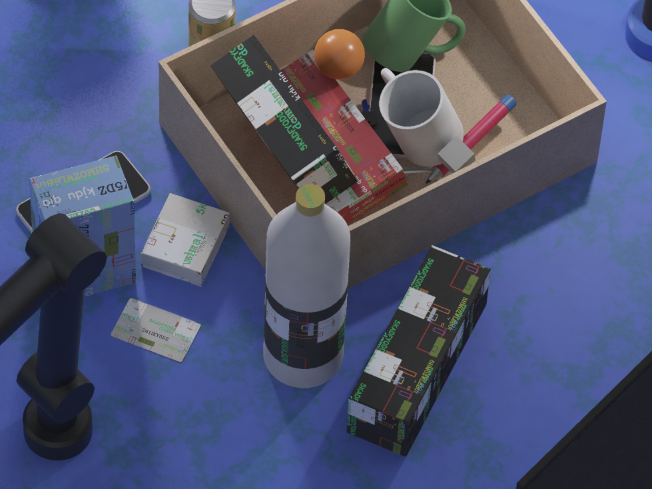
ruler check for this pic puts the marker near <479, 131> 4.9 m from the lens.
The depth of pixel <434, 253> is 4.76 m.
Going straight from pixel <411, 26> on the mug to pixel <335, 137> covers 0.17 m.
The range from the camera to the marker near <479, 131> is 4.9 m.
